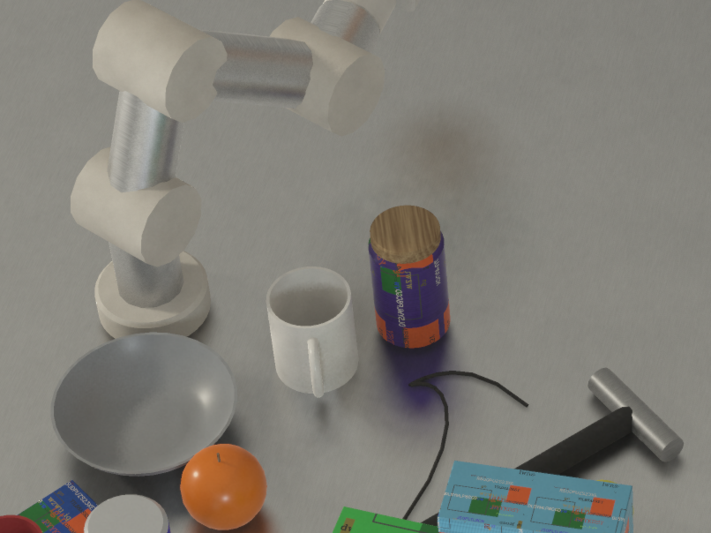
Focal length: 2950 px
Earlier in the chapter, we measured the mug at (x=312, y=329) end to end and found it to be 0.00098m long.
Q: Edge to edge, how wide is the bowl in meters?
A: 0.17m
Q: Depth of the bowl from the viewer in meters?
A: 2.8m
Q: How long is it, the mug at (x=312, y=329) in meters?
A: 0.00098m can't be right. It looks like about 0.13m.
